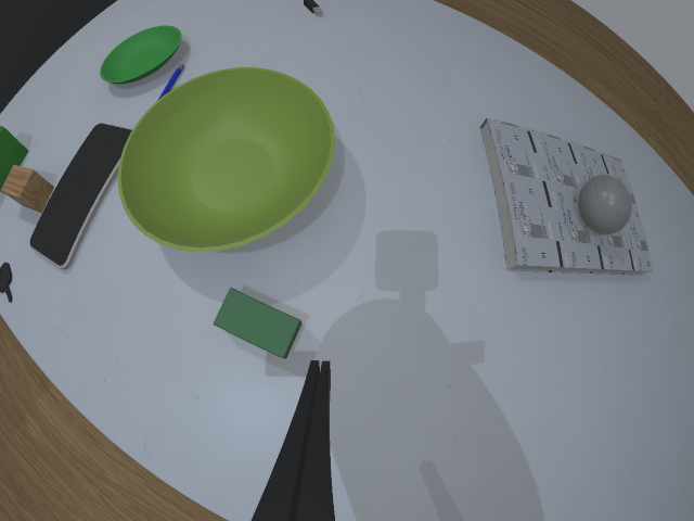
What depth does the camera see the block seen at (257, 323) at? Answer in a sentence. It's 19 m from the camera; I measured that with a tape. Roughly 19cm. The 19 m figure must have the wrong number or unit.
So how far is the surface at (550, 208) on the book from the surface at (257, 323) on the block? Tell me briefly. Estimated: 26.4cm.
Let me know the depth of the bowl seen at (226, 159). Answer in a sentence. That's 24.4cm.
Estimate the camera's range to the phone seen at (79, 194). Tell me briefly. Depth: 21.6cm.
